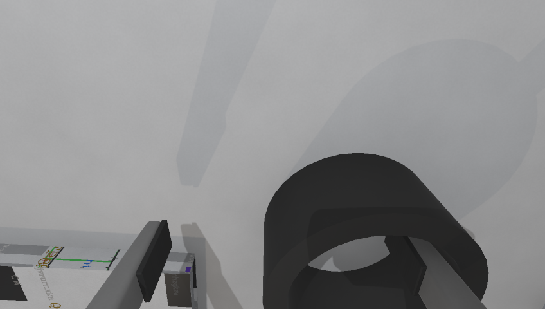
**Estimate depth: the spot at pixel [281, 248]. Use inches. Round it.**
5

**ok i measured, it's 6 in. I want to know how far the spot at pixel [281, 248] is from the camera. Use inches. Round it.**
6

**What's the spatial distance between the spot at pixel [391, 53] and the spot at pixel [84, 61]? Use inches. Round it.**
7

